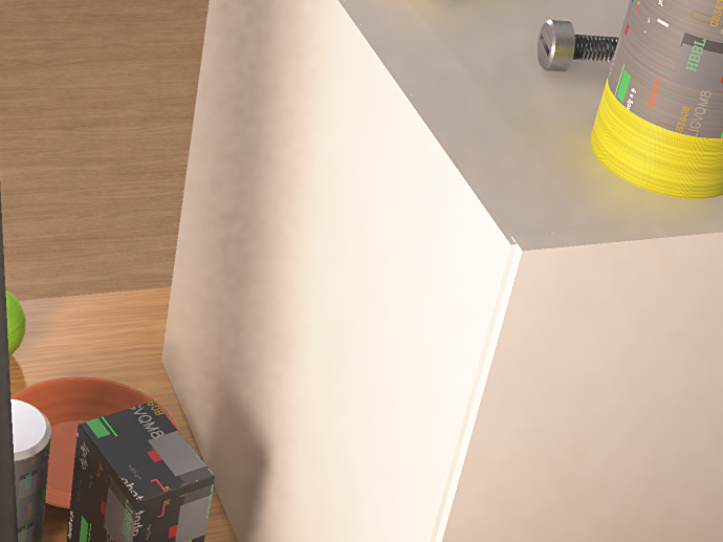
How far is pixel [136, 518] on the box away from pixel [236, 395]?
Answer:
about 197 mm
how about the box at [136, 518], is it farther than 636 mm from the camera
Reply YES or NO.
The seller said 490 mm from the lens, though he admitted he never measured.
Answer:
YES
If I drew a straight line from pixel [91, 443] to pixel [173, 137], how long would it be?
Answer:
about 2090 mm
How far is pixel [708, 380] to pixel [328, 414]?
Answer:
about 269 mm
